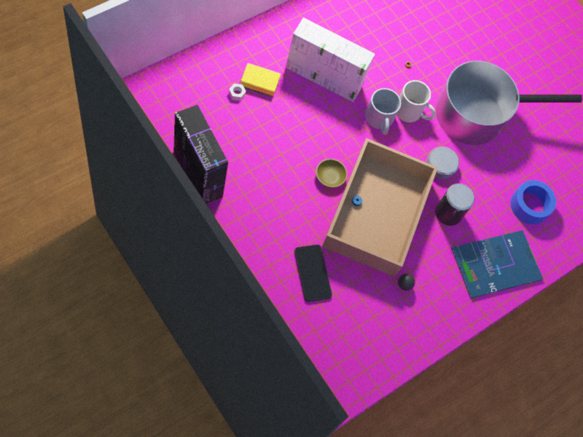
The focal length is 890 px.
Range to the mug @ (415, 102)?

Around 2.5 m

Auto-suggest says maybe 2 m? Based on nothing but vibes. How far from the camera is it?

Around 2.5 m

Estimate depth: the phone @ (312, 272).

Around 2.2 m

